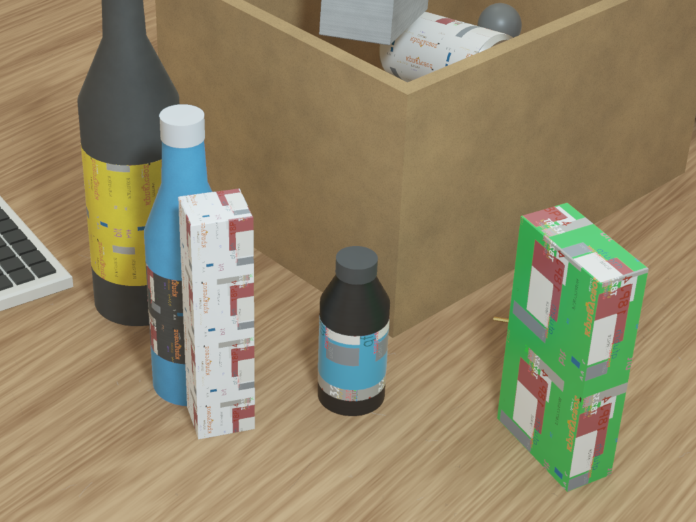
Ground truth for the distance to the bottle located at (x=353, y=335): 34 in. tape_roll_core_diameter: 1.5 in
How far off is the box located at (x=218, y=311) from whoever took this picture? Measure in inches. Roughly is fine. That's 33 in.
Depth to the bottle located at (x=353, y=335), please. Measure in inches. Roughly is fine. You said it's 34 in.
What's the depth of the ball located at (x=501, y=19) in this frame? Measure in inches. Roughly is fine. It's 42 in away.
